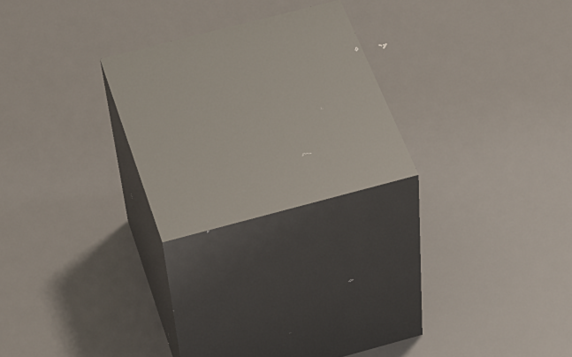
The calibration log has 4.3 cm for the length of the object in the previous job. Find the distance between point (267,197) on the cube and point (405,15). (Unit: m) 0.088 metres
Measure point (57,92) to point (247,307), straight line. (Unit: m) 0.076 metres
